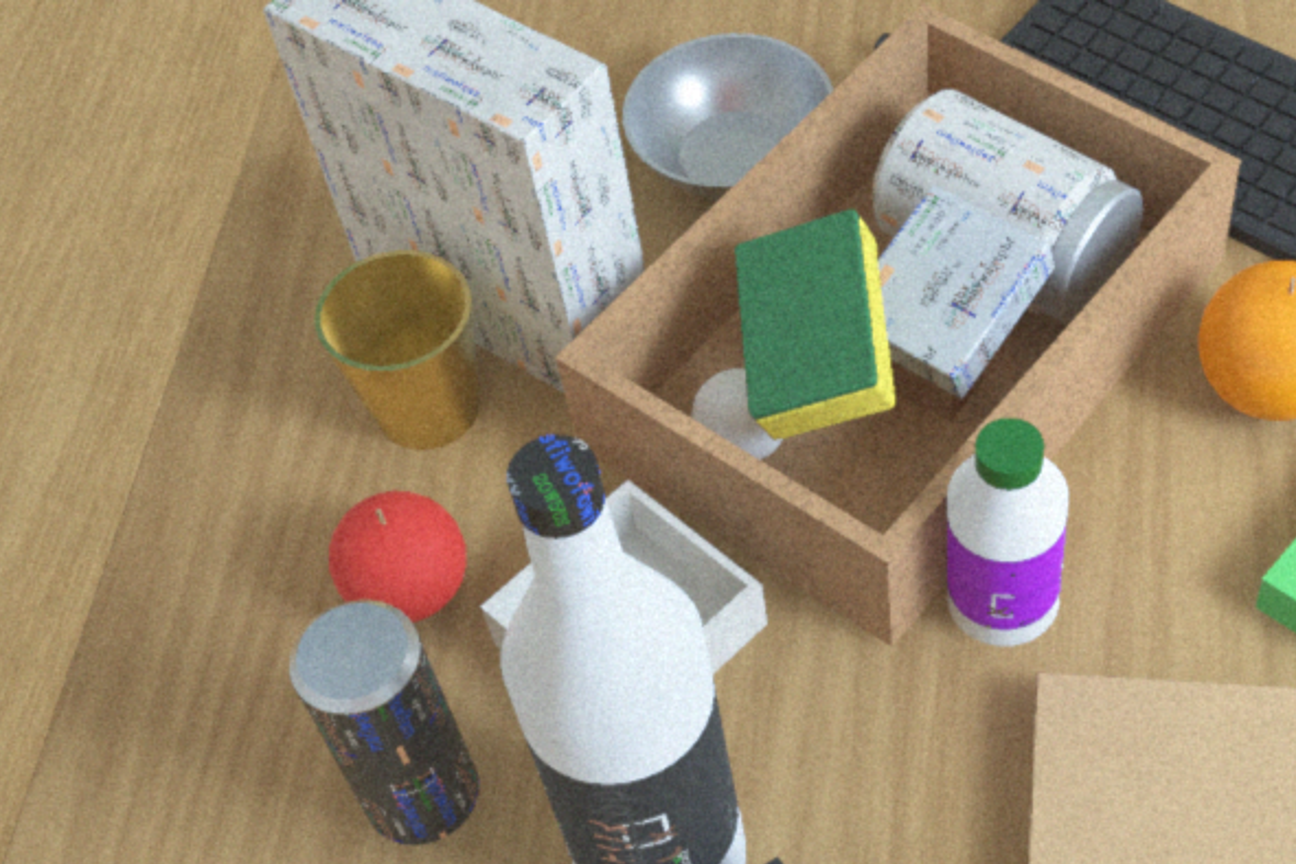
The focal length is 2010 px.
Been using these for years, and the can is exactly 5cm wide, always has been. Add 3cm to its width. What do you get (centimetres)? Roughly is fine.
8
